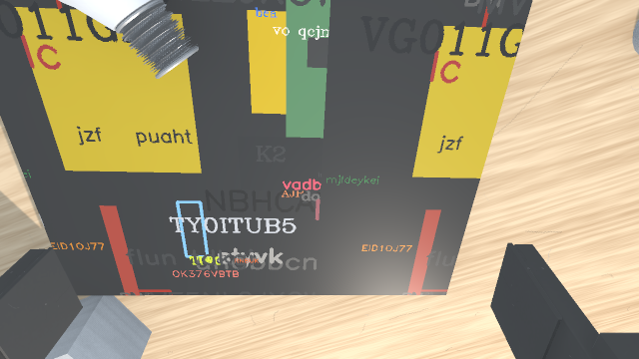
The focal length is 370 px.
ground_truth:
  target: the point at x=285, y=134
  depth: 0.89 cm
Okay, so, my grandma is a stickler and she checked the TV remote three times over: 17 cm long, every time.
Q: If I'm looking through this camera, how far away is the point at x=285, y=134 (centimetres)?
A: That 0.89 cm doesn't fit this picture. I'd estimate 11.8 cm.
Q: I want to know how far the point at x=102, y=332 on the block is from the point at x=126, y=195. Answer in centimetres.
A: about 6.7 cm
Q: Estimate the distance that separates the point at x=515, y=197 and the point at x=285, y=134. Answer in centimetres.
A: about 9.8 cm
